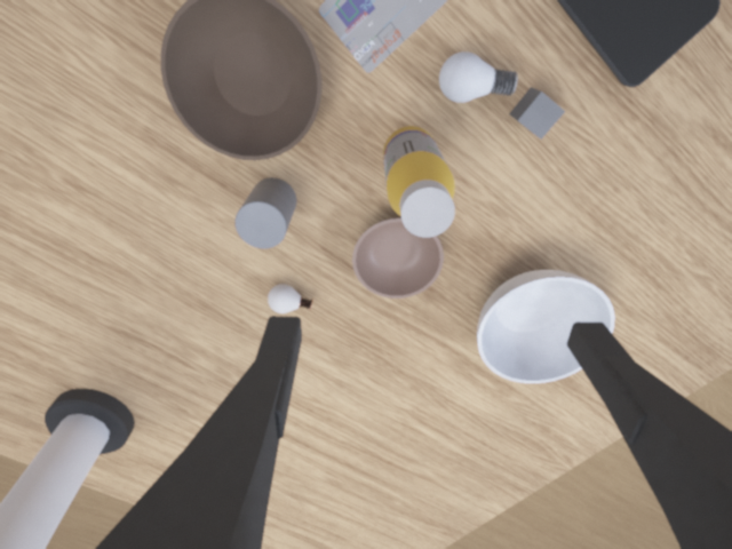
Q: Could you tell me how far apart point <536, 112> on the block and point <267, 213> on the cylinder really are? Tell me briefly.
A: Straight line: 21cm.
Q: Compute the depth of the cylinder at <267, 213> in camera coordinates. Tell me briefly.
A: 32cm from the camera.
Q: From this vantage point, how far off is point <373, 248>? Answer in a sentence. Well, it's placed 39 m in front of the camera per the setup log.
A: It looks closer to 39cm, so I'd double-check that 39 m.
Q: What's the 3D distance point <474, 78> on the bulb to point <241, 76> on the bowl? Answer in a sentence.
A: It comes to 17cm.
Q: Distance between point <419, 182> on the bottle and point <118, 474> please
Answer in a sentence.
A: That's roughly 56cm.
